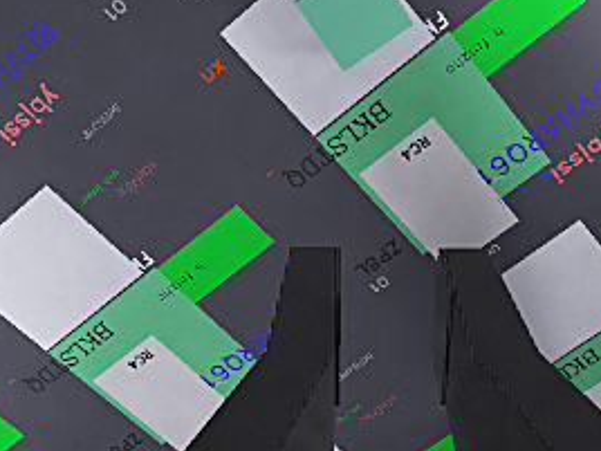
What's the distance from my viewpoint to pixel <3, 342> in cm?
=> 47.3 cm
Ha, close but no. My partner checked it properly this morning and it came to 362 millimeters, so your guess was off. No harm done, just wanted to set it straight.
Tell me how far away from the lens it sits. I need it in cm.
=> 36.2 cm
